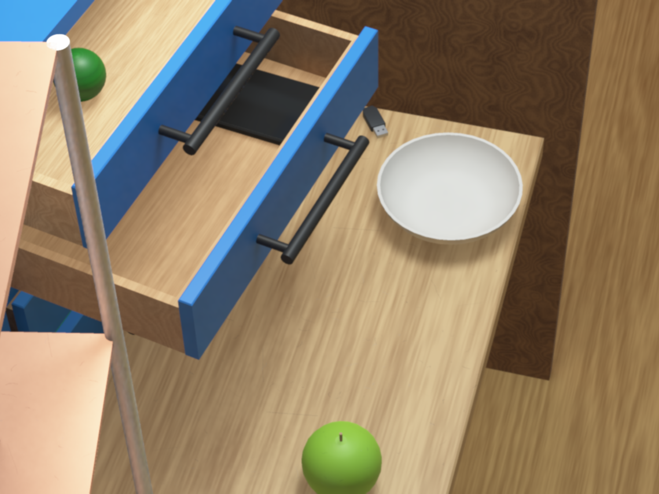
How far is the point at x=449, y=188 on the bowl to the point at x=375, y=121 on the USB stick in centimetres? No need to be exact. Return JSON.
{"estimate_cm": 11}

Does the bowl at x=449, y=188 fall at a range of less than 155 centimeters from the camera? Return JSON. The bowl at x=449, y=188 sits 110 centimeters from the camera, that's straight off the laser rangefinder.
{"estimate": true}

